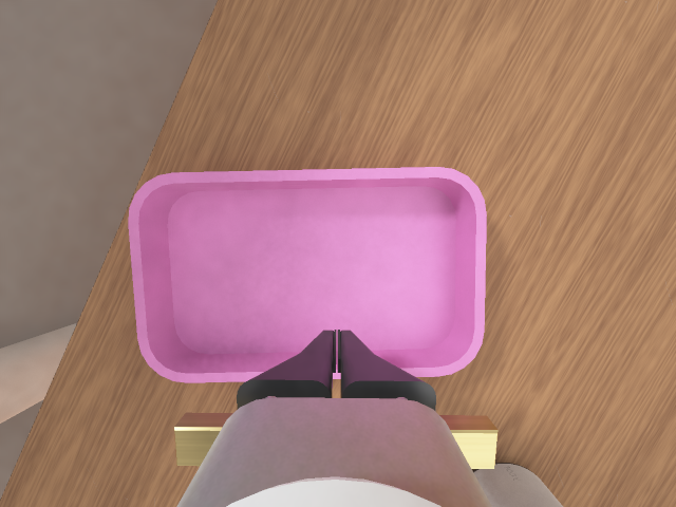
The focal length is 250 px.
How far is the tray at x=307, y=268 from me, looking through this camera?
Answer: Close to 171 millimetres.
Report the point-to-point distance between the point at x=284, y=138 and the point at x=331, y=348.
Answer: It comes to 138 millimetres.
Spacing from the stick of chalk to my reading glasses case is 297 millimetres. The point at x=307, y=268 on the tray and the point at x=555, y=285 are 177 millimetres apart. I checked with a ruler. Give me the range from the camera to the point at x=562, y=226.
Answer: 173 millimetres.
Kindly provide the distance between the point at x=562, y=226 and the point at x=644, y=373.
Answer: 127 millimetres
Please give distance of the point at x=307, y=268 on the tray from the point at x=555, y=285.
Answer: It's 177 millimetres.
